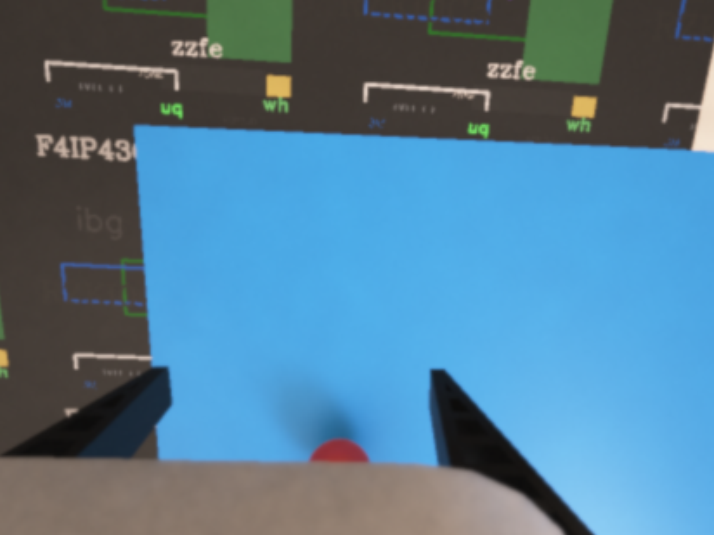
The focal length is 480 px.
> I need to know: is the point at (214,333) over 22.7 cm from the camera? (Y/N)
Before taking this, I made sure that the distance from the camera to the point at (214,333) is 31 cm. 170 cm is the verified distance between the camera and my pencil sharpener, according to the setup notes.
Y.
